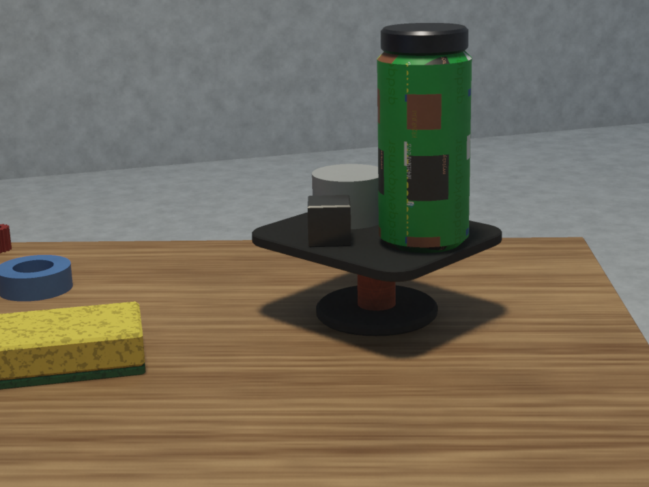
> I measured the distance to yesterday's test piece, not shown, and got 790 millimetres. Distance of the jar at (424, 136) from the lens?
Roughly 684 millimetres.
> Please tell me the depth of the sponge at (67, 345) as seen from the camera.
It's 675 millimetres away.
